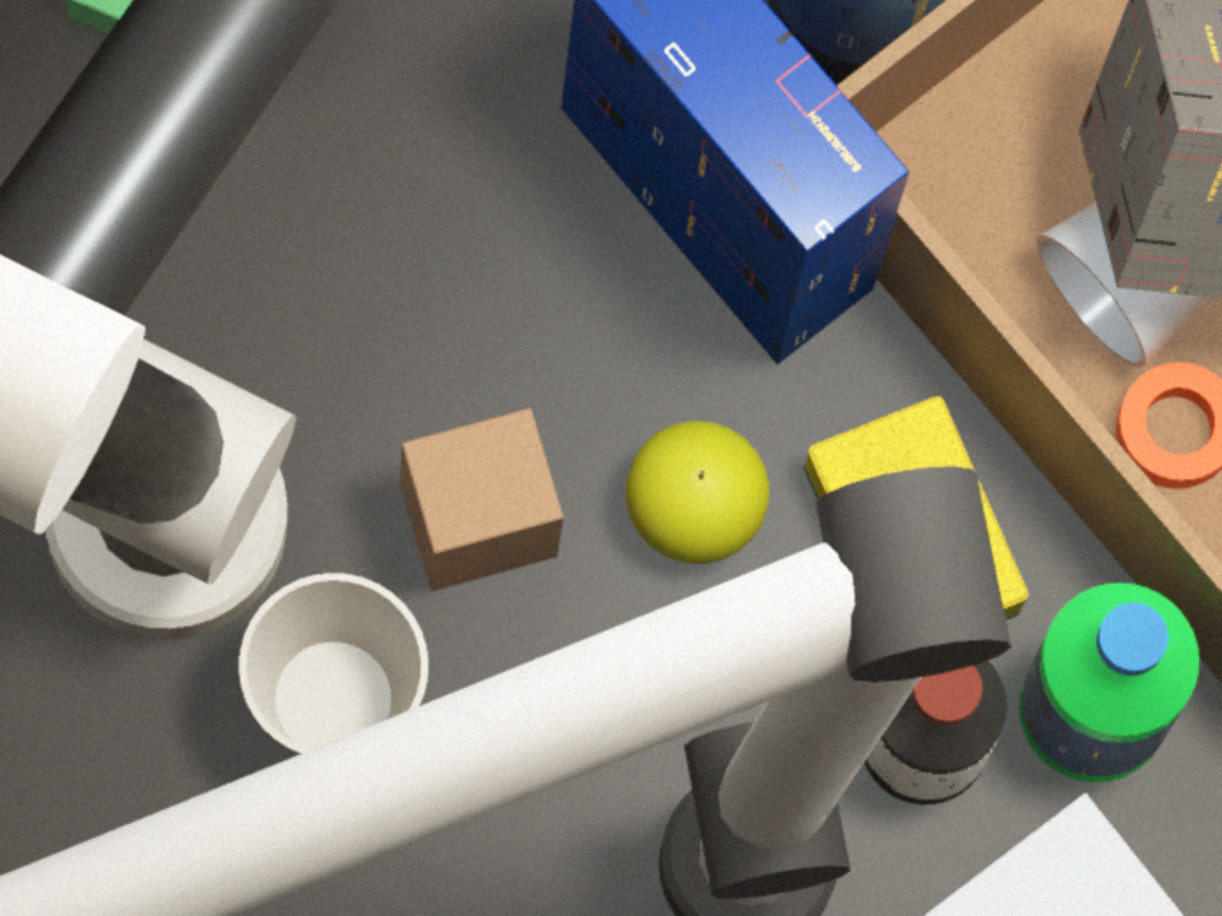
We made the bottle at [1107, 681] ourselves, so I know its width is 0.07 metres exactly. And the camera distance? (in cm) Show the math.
Physical size ≈ 7.0 cm, as given
Edges: (1041, 649), (1177, 717)
Apparent size = √((1177 − 1041)² + (717 − 649)²) = 152 px
Focal length ≈ 7030 px
Depth = focal length × physical size / apparent size = 7030 × 7.0 / 152 = 323.8 cm
